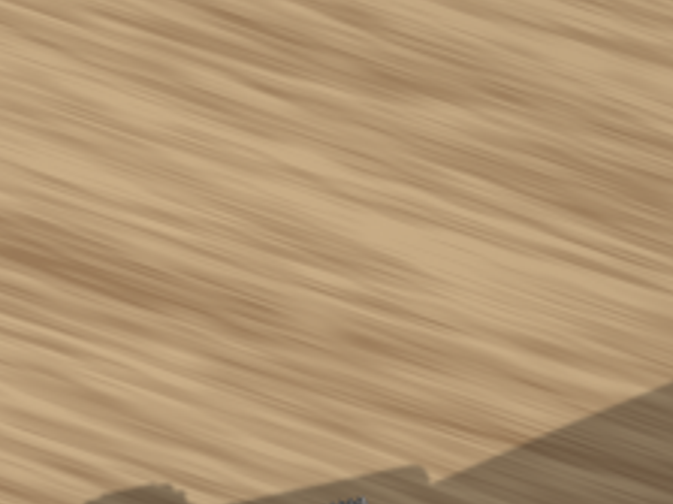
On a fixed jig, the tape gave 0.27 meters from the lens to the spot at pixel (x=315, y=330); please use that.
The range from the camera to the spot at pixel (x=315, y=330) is 0.27 meters.
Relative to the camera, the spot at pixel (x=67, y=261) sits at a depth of 0.27 meters.
